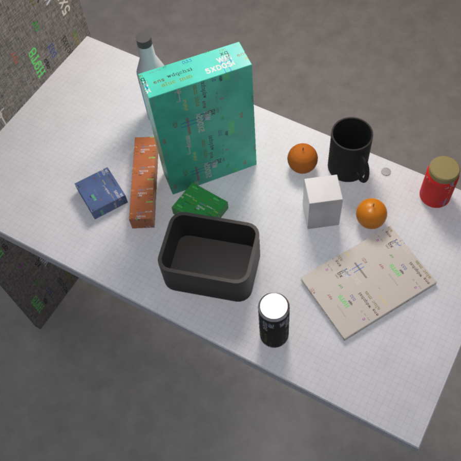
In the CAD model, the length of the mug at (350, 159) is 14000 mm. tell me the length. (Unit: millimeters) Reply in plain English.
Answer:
It looks closer to 133 mm, so I'd double-check that 14000 mm.
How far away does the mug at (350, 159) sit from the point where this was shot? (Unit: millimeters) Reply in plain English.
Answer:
I'd say 1322 mm.
